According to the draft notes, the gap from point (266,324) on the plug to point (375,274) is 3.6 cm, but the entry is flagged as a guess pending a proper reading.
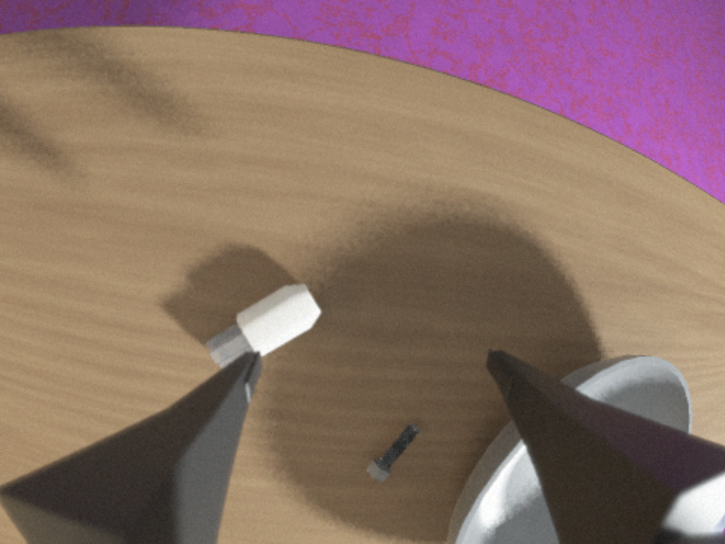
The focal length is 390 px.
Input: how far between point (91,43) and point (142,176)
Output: Roughly 7 cm.
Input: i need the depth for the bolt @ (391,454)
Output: Roughly 15.2 cm.
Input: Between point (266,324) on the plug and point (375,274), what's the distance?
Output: Roughly 4.6 cm.
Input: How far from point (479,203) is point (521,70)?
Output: Roughly 103.8 cm.
